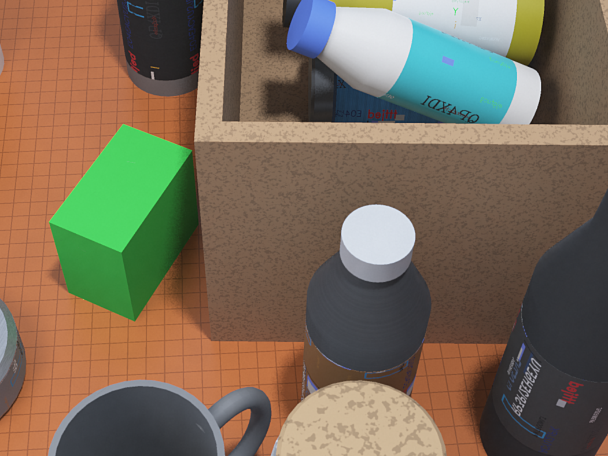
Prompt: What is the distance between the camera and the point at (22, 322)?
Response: ~23.4in

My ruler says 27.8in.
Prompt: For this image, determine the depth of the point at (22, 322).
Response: 27.8in

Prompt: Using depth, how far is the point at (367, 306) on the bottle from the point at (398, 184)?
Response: ~3in

